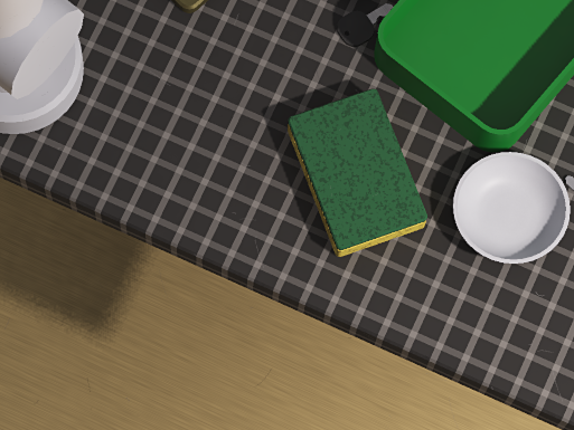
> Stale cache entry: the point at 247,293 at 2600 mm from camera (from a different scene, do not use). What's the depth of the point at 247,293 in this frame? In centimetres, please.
247 centimeters.
